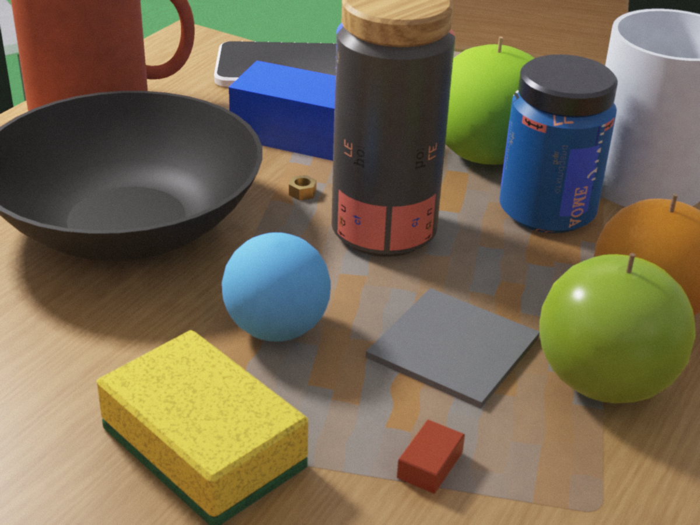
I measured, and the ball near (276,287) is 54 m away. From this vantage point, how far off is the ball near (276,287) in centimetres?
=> Roughly 54 cm. The 54 m figure must have the wrong number or unit.
